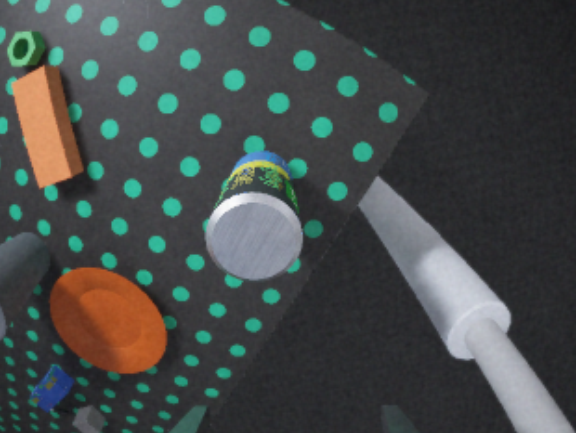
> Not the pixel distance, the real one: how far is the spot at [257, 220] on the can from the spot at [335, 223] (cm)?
15.9
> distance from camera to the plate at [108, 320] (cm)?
35.5
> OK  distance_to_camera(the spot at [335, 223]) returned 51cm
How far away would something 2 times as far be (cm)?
102
